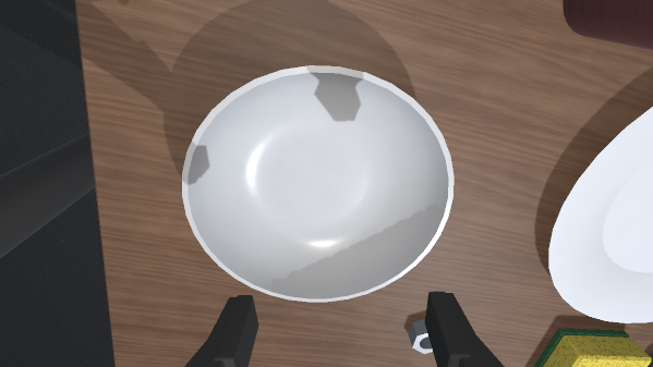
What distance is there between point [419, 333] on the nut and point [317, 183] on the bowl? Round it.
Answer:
They're about 16cm apart.
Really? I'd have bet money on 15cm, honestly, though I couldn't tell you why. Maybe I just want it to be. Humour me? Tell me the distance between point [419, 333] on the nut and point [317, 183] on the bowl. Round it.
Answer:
Straight line: 16cm.
